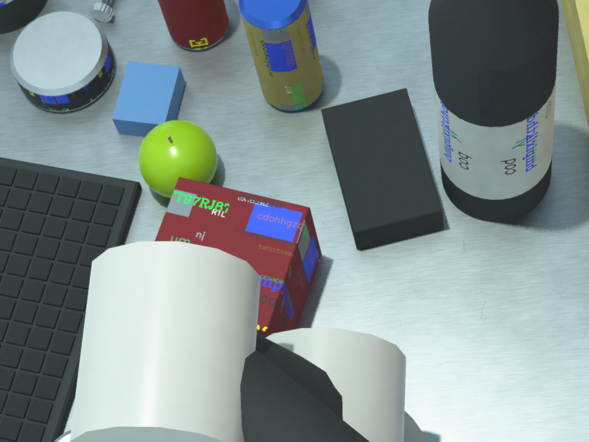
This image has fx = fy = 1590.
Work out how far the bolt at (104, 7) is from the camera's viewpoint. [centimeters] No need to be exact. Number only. 138
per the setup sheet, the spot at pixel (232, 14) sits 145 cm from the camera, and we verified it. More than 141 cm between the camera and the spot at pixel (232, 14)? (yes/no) Yes.
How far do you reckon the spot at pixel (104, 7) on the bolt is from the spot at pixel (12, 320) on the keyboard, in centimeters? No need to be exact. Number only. 31
